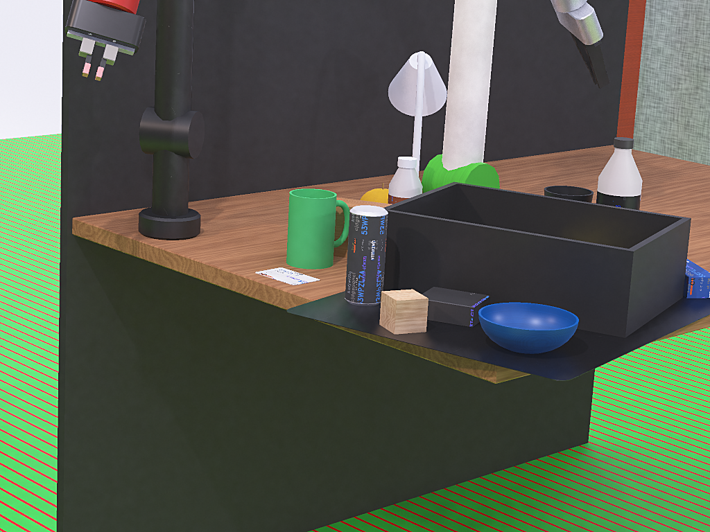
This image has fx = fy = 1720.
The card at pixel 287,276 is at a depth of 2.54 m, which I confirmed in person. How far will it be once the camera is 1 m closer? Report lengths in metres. 1.54 m
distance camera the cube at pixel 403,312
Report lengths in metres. about 2.28 m
